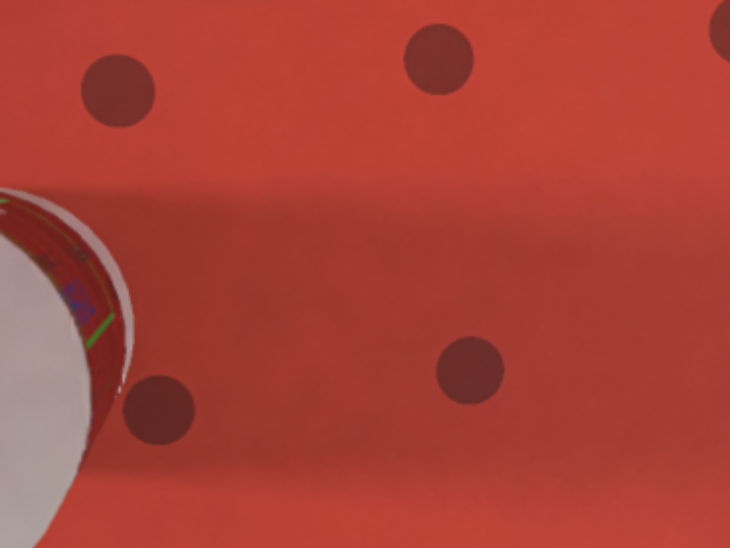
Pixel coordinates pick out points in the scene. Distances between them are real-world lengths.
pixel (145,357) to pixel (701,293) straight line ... 0.09 meters.
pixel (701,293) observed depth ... 0.21 meters.
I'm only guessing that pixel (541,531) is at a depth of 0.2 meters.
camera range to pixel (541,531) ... 0.21 meters.
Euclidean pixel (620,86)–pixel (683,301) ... 0.04 meters.
